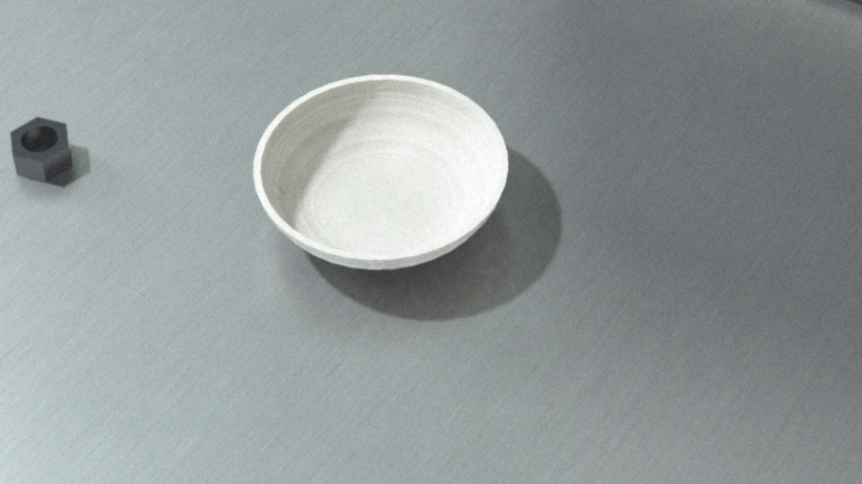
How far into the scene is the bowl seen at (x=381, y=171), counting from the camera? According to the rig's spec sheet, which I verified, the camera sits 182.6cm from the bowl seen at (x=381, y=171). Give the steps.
Depth = 182.6 cm (given)
There's nothing to calculate: the depth is 182.6 cm.
